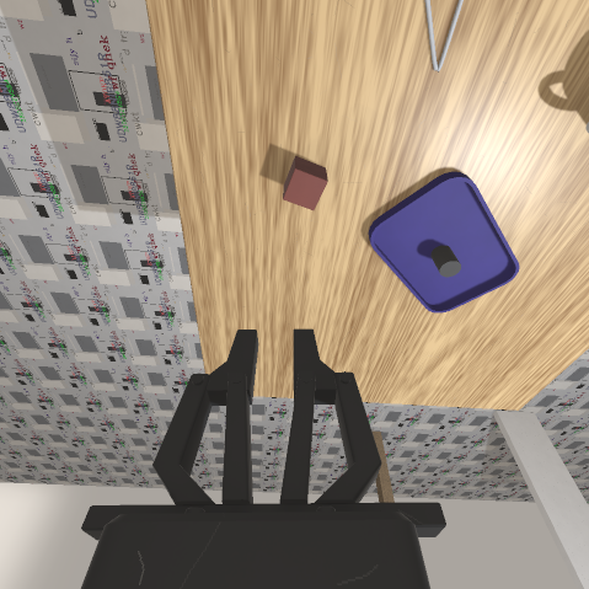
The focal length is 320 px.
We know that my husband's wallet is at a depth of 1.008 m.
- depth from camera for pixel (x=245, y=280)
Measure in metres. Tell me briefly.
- The scene depth at pixel (x=245, y=280) is 0.501 m.
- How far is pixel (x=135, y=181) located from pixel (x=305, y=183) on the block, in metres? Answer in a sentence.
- Going straight from pixel (x=305, y=183) on the block to pixel (x=135, y=181) covers 1.245 m.
